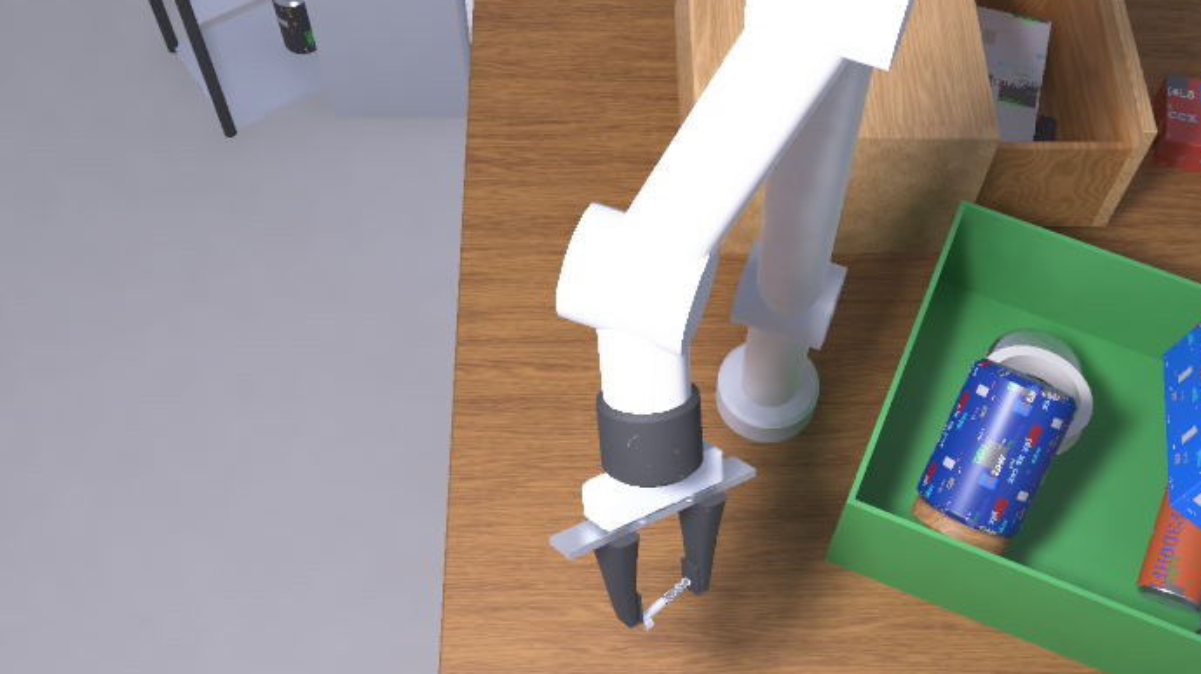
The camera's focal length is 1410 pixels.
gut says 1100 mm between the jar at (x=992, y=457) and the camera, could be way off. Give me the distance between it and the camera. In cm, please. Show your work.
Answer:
Actual size ≈ 13.2 cm
Endpoints: (955, 536), (1029, 377)
Size in pixels = √((1029 - 955)² + (536 - 377)²) = 175 px
Depth = focal length · actual size / size in pixels = 1410 · 13.2 / 175 = 106.4 cm
